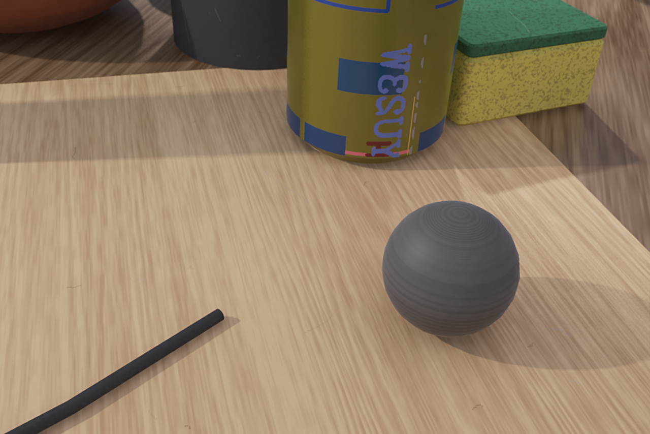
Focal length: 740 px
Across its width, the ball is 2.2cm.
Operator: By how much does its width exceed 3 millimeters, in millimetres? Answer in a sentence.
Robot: That comes to 19 millimeters.
